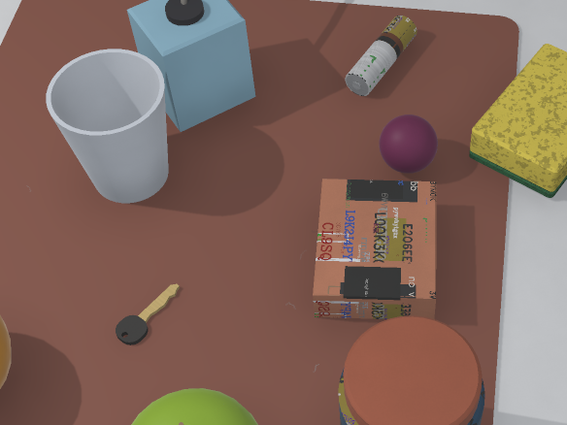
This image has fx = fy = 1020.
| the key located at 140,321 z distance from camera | 64.2 centimetres |
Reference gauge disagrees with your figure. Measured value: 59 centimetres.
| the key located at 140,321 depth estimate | 59 centimetres |
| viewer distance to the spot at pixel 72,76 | 61.9 centimetres |
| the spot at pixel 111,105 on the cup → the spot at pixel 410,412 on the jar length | 30 centimetres |
